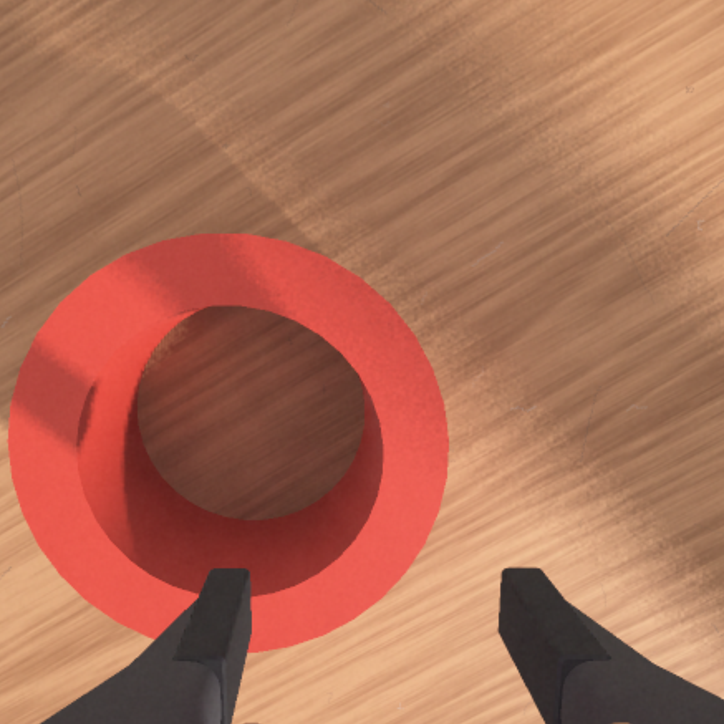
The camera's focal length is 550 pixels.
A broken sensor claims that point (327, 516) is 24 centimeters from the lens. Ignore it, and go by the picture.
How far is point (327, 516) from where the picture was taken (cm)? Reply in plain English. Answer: Measured from the camera, point (327, 516) is 16.9 centimeters away.
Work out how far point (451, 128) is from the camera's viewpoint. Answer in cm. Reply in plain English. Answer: The z-distance from the camera to point (451, 128) is 17.4 centimeters.
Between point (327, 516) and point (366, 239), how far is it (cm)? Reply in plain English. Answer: Taking depth into account, point (366, 239) and point (327, 516) are 8.8 centimeters apart.
